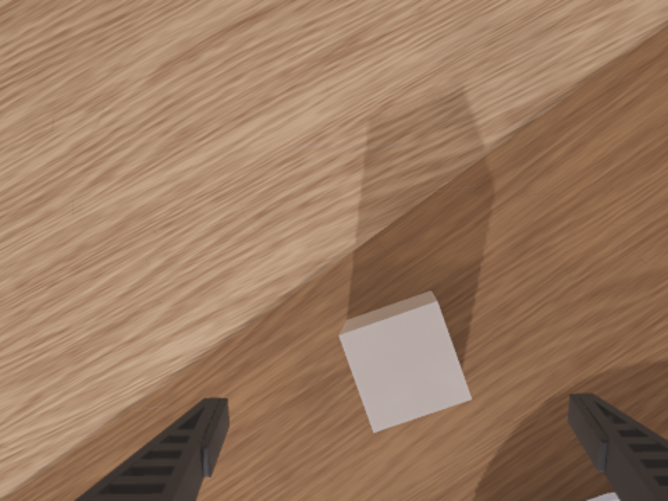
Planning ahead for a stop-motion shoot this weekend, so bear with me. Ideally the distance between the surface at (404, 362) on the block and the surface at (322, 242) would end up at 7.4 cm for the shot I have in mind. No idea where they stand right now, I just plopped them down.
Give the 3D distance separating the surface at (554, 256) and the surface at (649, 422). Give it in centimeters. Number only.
8.3
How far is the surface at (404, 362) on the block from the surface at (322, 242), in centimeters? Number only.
7
